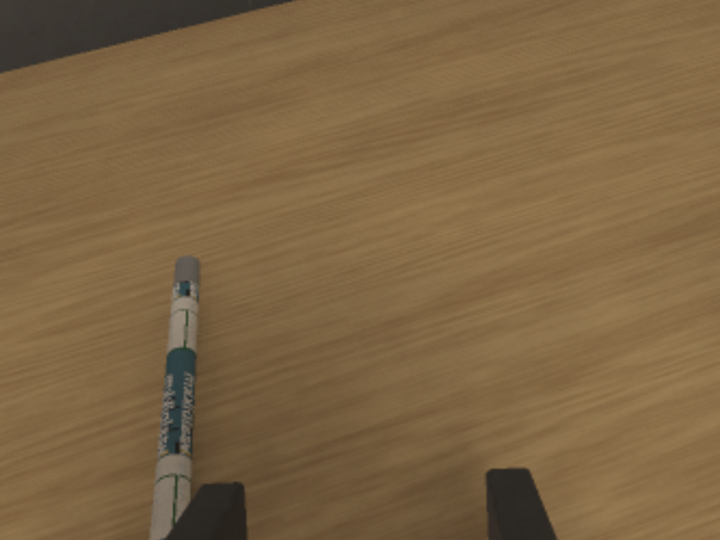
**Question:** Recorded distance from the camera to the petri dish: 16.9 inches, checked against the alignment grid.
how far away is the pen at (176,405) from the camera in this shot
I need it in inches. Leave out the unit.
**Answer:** 6.5

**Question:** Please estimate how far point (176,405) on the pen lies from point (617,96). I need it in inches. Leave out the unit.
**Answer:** 7.4

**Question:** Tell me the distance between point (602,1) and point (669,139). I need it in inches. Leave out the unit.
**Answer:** 5

